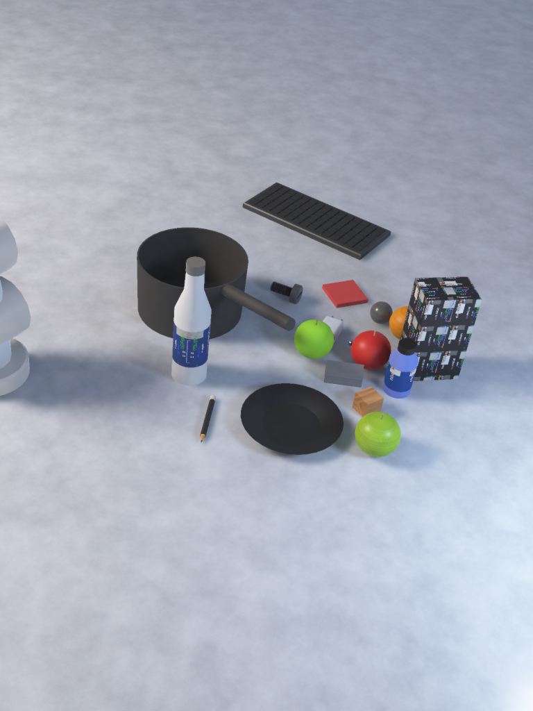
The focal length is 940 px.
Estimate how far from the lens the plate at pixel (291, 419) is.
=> Approximately 1.54 meters.
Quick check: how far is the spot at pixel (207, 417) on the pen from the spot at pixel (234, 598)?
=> Approximately 0.34 meters.
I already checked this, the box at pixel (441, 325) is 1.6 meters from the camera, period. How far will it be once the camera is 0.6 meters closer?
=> 1 meter.
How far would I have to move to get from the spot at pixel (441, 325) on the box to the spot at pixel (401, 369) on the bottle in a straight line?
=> Approximately 0.1 meters.
